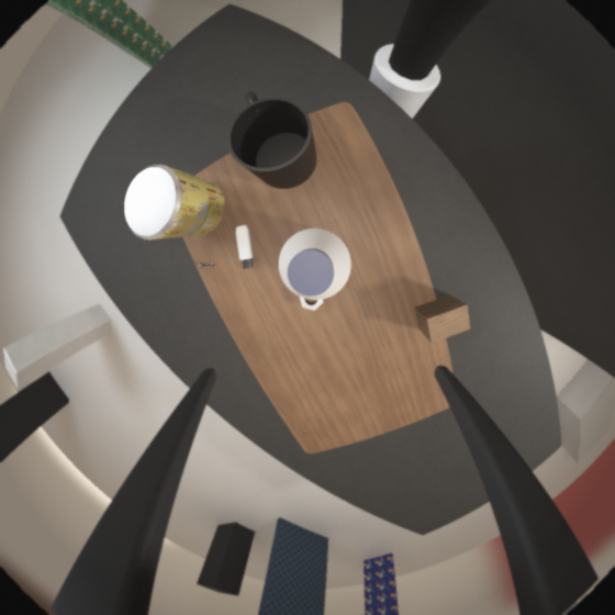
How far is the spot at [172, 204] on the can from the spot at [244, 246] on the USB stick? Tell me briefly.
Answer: Approximately 11.6 cm.
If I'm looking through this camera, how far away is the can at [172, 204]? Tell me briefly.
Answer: 18.6 cm.
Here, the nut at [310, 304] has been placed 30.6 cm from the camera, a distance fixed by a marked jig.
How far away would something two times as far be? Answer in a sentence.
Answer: That would be 61.2 cm.
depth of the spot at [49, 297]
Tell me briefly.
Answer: 111.2 cm.
